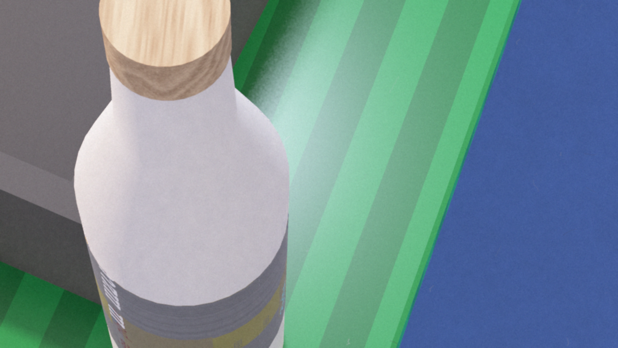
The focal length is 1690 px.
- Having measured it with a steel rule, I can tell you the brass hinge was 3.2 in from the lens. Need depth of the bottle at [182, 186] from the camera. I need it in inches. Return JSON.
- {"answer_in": 17}
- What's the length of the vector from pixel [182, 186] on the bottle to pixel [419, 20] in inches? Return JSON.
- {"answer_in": 9.4}
